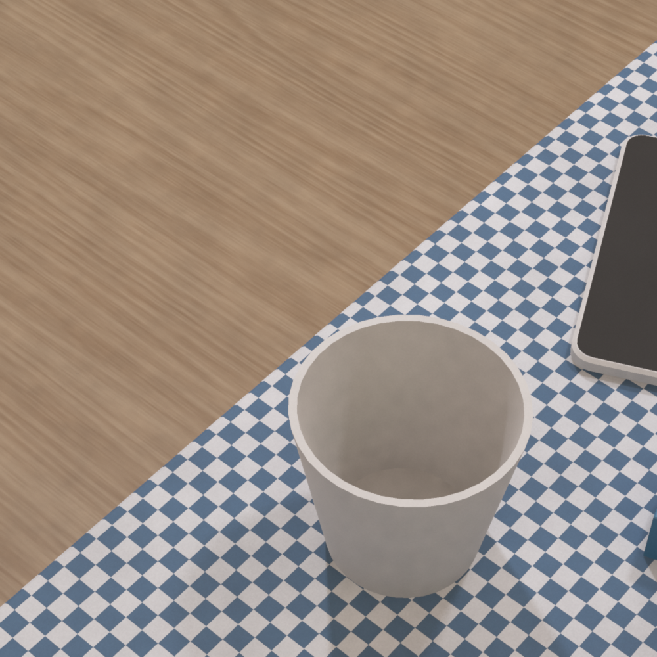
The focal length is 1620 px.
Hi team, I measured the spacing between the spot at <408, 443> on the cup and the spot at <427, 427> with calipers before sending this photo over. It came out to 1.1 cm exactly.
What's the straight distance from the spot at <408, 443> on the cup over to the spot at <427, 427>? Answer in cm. 1.1 cm
